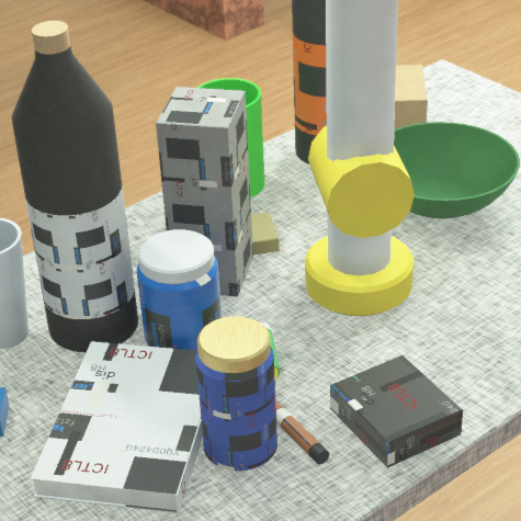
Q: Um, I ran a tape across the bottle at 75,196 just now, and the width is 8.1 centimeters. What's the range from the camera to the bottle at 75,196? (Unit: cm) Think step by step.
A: Physical span = 8.1 cm, as given
Edge pixels: (25, 193), (121, 177)
Span in pixels = √((121 − 25)² + (193 − 177)²) = 97 px
Focal length ≈ 1300 px
Depth = focal length × physical span ÷ span in pixels = 1300 × 8.1 ÷ 97 = 108.6 cm
